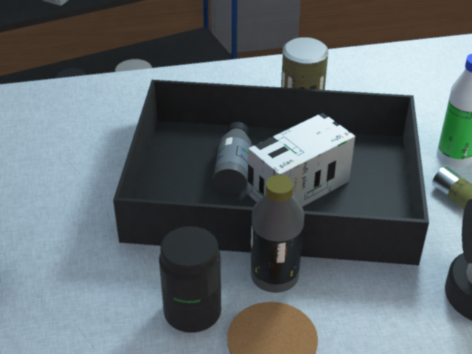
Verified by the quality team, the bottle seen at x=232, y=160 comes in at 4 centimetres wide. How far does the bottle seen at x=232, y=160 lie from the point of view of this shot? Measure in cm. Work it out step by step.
Real size = 4.0 cm (as stated)
Edge pixels: (217, 156), (247, 160)
Size in the image = sqrt((247 - 217)^2 + (160 - 156)^2) = 30 px
Focal length: about 780 px
Depth = focal length * real size / size in the image = 780 * 4.0 / 30 = 104.0 cm
